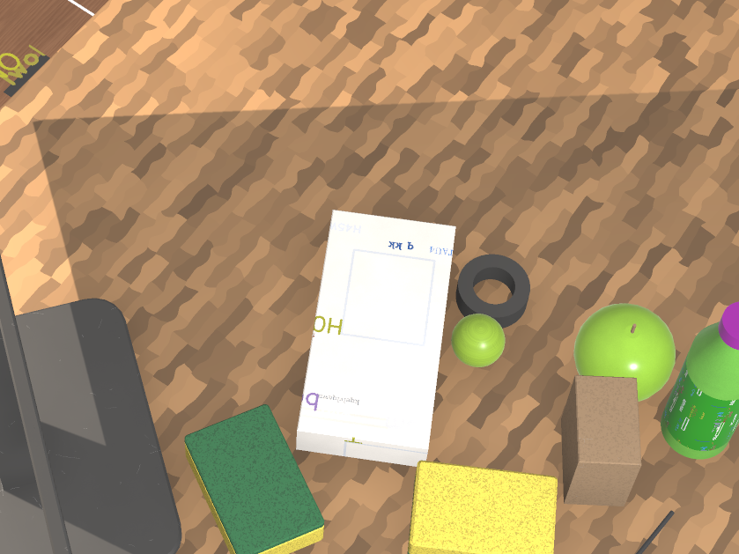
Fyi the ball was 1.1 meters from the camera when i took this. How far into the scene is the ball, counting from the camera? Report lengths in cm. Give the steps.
Depth = 110.0 cm, as given
There's nothing to calculate: the depth is 110.0 cm.
